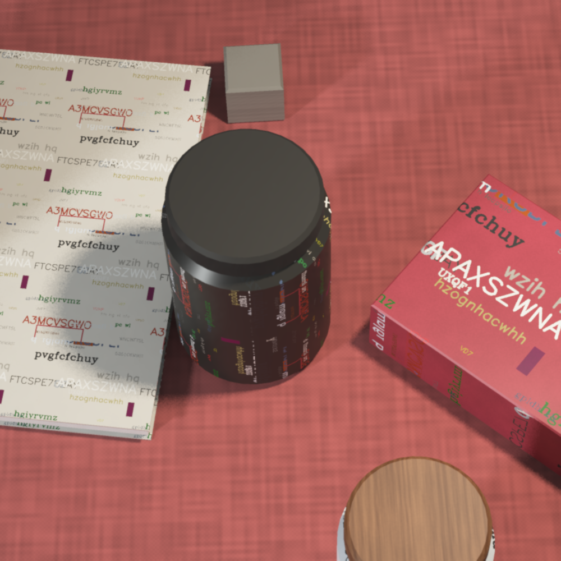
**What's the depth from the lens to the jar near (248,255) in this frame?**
73.8 cm

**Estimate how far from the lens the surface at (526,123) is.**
90.9 cm

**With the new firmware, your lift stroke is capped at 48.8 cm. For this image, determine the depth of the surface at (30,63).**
92.1 cm

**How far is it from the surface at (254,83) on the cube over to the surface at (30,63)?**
12.3 cm

